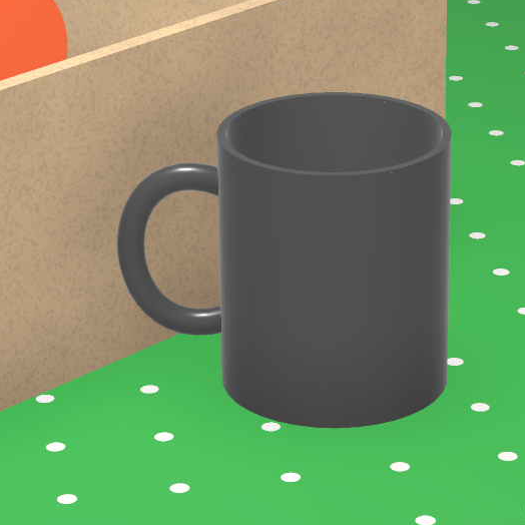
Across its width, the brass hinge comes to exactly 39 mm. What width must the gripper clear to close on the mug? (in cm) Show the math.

Depth: about 91.3 cm
Endpoints: (117, 256), (447, 261)
Size in pixels = sqrt((447 - 117)^2 + (261 - 256)^2) = 330 px
Focal length: about 2570 px
Real size = depth * size in pixels / focal length = 91.3 * 330 / 2570 = 11.7 cm
